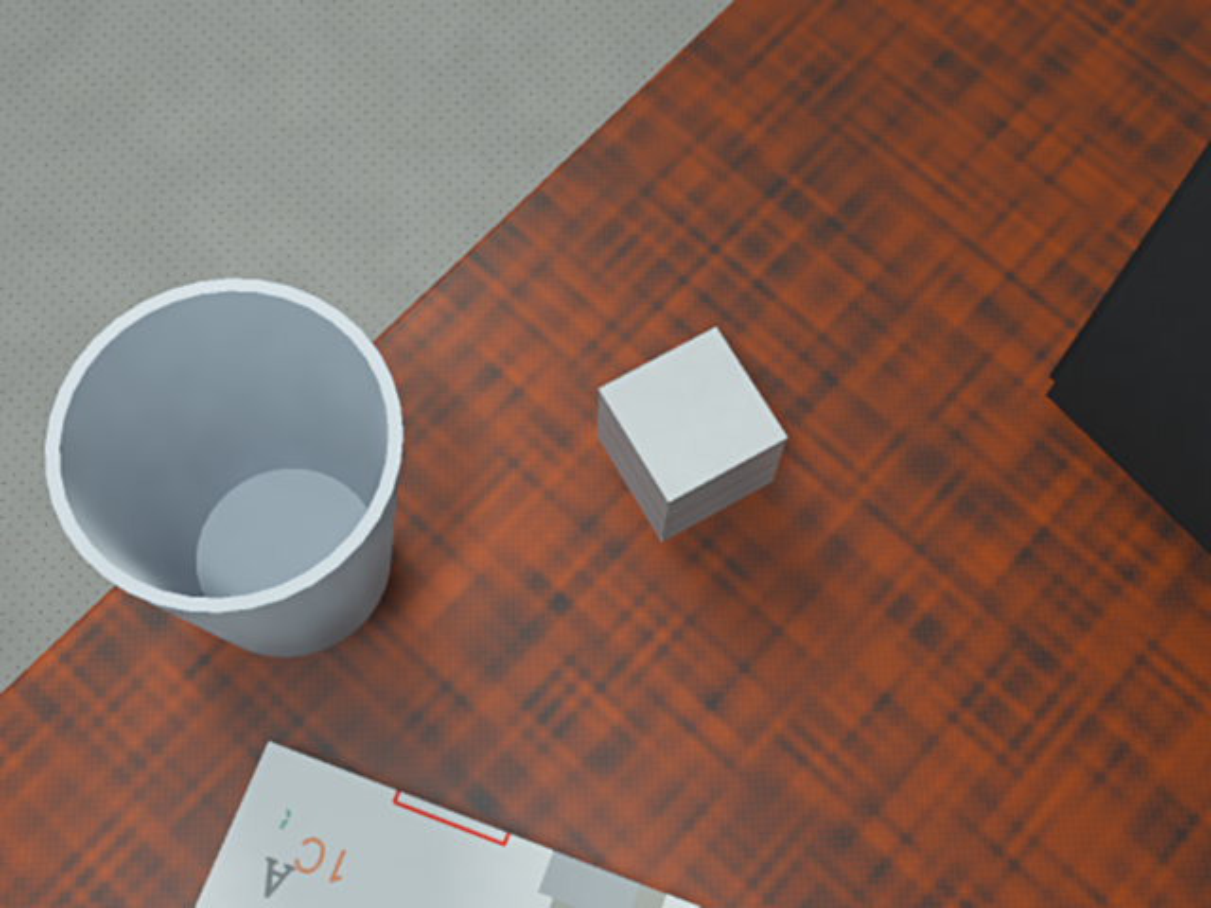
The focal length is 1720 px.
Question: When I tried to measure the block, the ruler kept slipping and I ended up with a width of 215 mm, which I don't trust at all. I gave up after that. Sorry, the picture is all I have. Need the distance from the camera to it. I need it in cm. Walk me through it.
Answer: Actual span ≈ 4.6 cm
Edges: (619, 472), (757, 395)
Apparent span = √((757 - 619)² + (472 - 395)²) = 158 px
Distance = focal length · actual span / apparent span = 1720 · 4.6 / 158 = 50.1 cm
